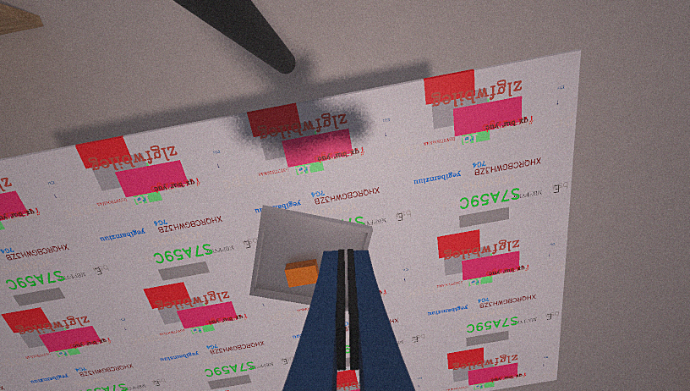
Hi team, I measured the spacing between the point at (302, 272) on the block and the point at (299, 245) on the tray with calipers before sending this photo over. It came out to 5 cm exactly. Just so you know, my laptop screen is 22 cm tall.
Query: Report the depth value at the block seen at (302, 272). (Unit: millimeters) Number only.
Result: 500
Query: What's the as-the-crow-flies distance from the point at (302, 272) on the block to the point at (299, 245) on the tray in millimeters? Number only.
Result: 50
